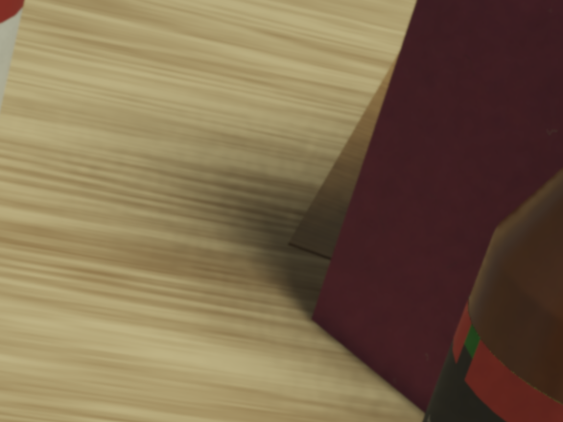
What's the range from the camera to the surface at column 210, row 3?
58 centimetres.
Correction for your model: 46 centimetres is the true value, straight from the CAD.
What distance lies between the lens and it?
46 centimetres.
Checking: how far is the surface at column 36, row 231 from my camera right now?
31.1 centimetres.
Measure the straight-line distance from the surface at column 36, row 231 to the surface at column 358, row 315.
6.3 centimetres.
